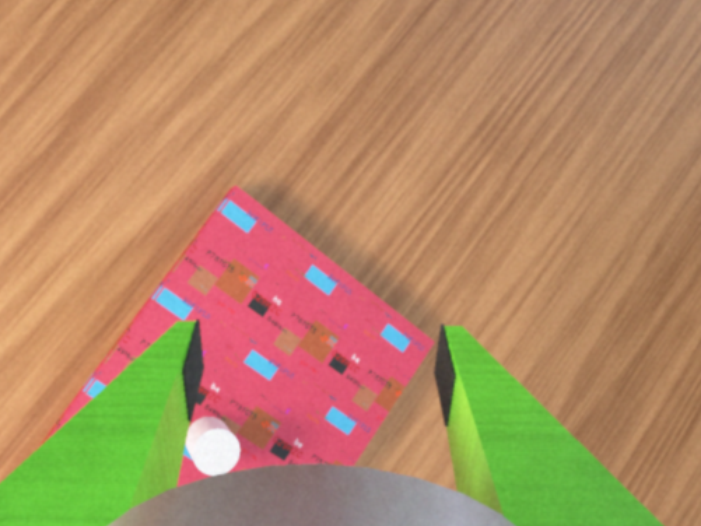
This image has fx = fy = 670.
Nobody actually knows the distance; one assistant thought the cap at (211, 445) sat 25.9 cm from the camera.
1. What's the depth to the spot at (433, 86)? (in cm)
42.9 cm
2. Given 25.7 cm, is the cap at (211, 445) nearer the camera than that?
nope
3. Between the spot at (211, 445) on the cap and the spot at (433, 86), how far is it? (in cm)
25.4 cm
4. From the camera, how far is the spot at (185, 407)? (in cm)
15.7 cm
